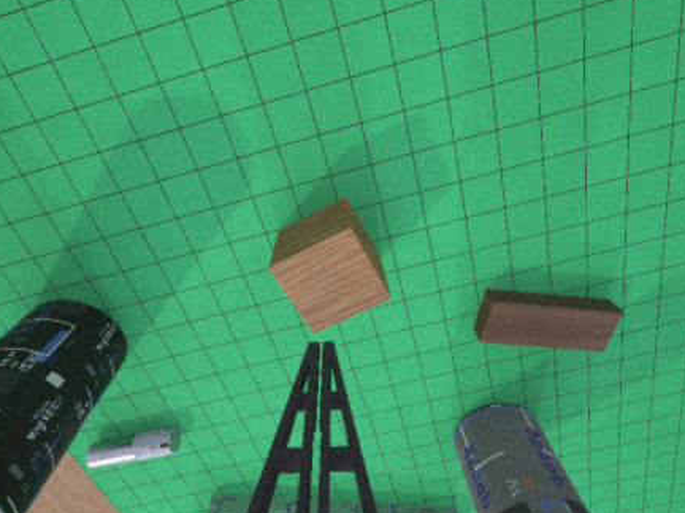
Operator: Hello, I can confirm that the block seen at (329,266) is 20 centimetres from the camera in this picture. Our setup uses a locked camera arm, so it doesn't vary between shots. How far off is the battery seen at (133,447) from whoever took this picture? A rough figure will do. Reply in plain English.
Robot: It's 30 centimetres away.
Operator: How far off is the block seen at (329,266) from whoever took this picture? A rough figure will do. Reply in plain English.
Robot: No need to estimate: it's 20 centimetres.
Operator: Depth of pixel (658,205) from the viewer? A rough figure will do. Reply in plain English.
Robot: It's 24 centimetres away.
